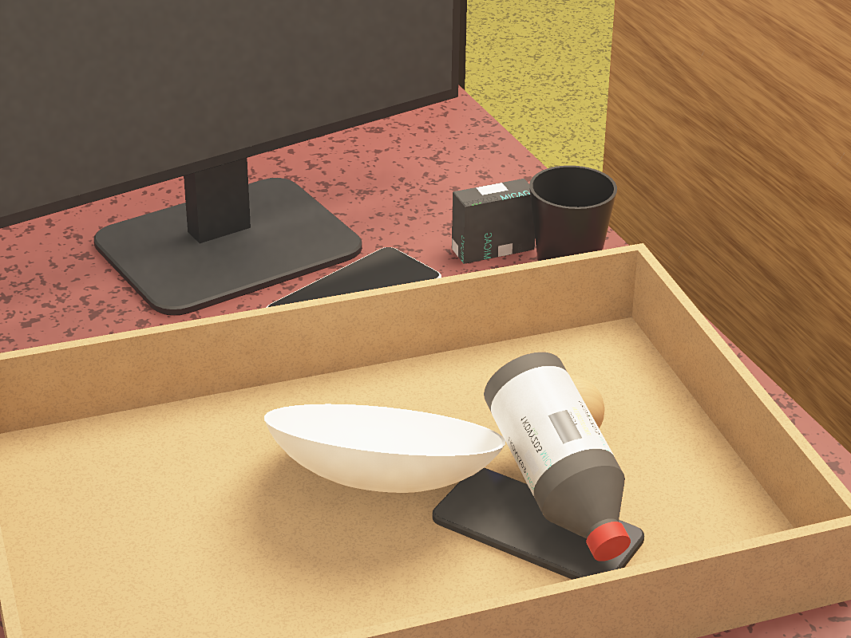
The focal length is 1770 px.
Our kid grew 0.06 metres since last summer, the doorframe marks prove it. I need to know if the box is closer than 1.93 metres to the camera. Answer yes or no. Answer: Yes
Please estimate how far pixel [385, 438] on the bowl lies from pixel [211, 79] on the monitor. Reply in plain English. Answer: Looks like 0.38 metres.
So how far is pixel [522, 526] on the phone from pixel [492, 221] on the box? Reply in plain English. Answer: Roughly 0.41 metres.
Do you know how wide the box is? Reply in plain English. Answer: I'd say 0.08 metres.
